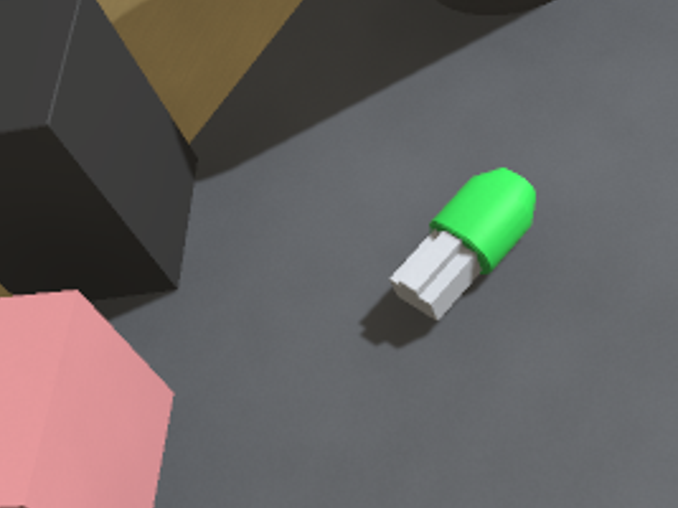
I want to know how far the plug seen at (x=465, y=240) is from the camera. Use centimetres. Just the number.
22.3

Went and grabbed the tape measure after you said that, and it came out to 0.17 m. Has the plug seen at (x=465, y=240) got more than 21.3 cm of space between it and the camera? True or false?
false

